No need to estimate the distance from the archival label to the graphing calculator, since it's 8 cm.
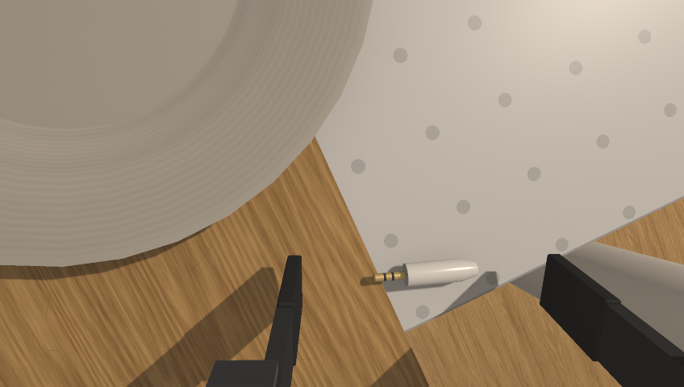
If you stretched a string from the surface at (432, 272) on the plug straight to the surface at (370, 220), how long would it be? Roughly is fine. About 3 cm.
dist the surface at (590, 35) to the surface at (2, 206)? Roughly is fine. Roughly 25 cm in a straight line.
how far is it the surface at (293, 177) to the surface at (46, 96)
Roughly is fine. Straight line: 10 cm.
